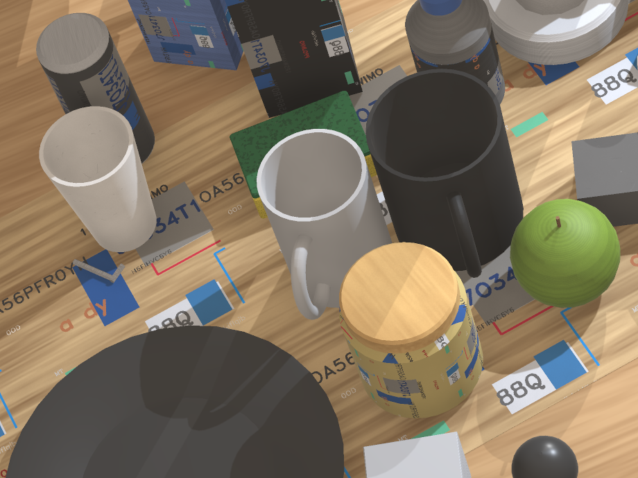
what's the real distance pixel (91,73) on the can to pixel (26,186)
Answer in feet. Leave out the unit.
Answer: 0.5
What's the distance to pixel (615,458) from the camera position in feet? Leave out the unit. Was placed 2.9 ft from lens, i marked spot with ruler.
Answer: 2.9
